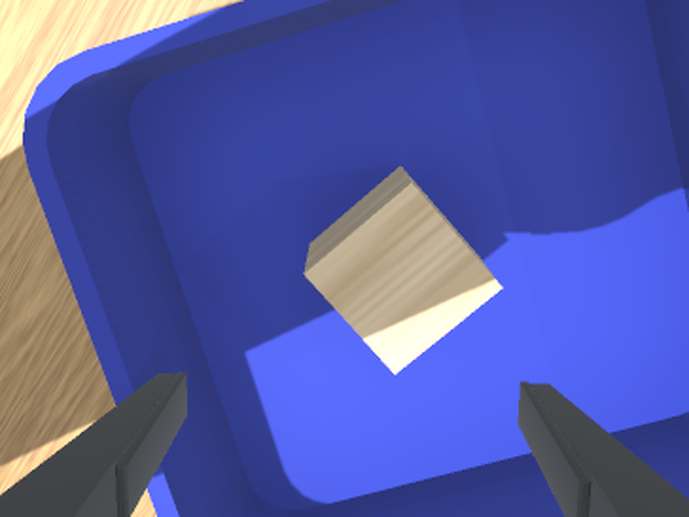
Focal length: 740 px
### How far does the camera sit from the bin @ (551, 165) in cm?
Approx. 25.8 centimetres.

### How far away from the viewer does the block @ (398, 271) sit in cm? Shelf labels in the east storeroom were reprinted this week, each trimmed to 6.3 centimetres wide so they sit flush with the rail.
Approx. 22.3 centimetres.

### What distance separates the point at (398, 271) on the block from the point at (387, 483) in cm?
Approx. 10.4 centimetres.

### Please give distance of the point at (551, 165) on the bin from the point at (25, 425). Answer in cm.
Approx. 21.9 centimetres.

